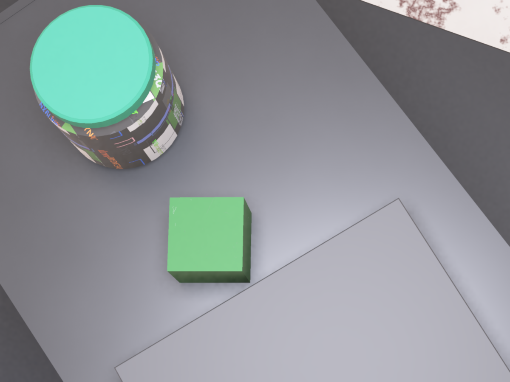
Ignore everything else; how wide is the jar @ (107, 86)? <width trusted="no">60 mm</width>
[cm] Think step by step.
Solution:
Distance ≈ 76.1 cm
Endpoints: (49, 118), (163, 57)
Size in the image = √((163 - 49)² + (118 - 57)²) = 129 px
Focal length ≈ 1170 px
True size = distance × size in the image / focal length = 76.1 × 129 / 1170 = 8.4 cm
